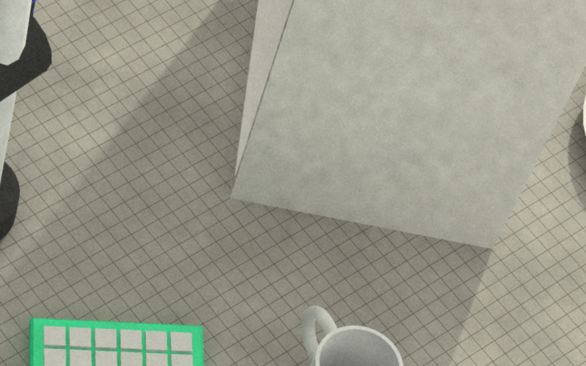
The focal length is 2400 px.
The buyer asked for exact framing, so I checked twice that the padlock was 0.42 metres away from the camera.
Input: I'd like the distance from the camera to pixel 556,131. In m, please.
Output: ~2.01 metres
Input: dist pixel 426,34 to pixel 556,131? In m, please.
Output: ~0.33 metres
